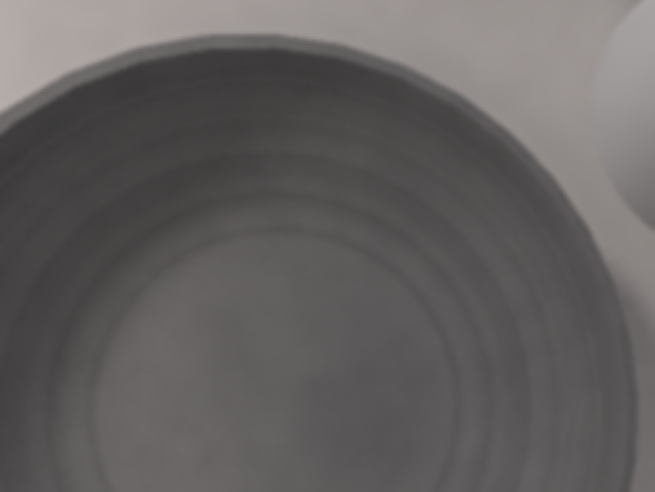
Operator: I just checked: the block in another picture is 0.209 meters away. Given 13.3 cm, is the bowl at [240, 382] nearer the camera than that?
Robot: no
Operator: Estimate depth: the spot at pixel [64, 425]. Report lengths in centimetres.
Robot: ~15.5 cm
